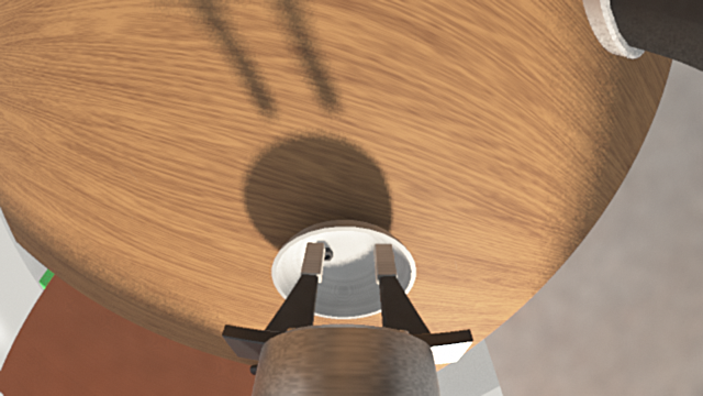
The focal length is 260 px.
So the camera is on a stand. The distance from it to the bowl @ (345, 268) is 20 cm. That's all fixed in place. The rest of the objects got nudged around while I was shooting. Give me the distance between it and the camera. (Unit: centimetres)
20 cm.
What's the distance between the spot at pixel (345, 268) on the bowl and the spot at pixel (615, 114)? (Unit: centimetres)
Around 27.6 cm.
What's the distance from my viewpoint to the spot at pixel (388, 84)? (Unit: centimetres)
Around 13 cm.
